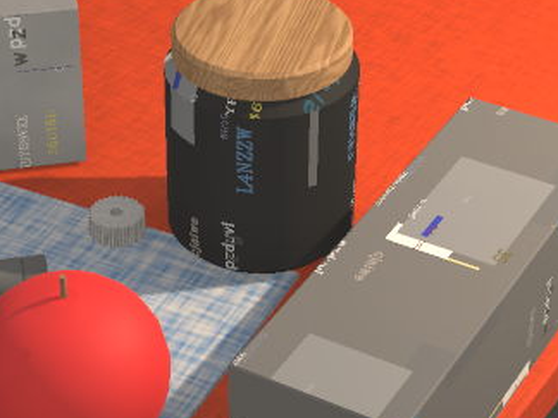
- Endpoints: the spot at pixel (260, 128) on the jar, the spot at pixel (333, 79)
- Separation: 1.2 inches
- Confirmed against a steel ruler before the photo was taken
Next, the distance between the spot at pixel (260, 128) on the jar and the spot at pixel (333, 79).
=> 1.2 inches
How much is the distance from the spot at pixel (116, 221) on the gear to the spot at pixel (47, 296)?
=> 4.7 inches
